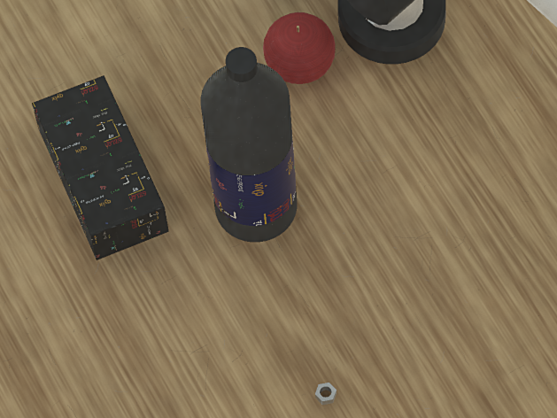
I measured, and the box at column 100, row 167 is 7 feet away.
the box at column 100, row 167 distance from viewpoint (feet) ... 7
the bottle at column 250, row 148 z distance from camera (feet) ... 7
